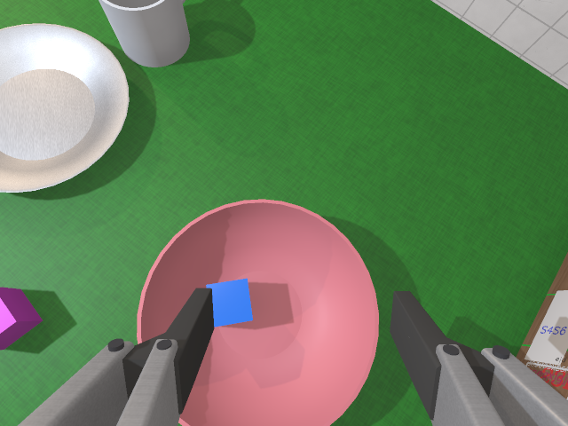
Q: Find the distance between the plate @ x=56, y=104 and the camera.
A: About 36 cm
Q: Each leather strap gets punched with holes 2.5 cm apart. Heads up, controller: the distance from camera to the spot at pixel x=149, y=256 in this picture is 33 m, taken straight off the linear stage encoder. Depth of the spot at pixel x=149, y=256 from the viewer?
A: That 33 m doesn't fit this picture. I'd estimate 33 cm.
